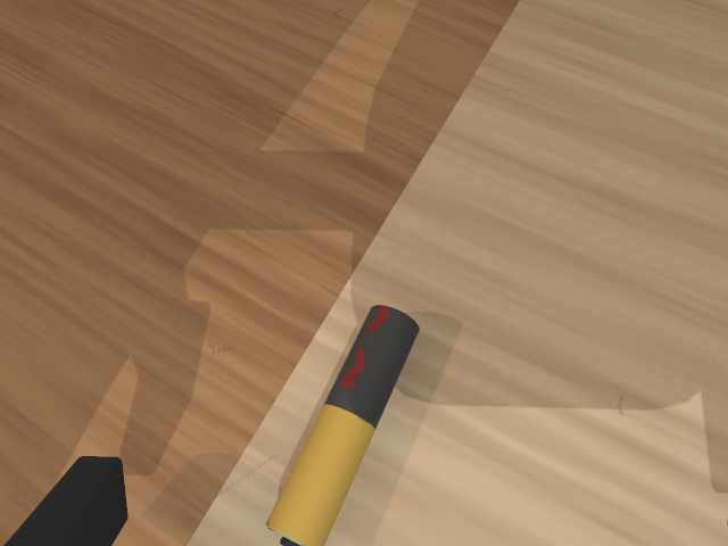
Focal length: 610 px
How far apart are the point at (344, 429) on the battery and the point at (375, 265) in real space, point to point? My estimate is 3.9 cm.
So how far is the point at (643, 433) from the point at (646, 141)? Around 7 cm.
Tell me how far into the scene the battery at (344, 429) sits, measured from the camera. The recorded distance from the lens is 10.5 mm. It looks closer to 10.5 cm, so I'd double-check that 10.5 mm.
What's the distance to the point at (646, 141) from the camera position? About 14.3 cm.
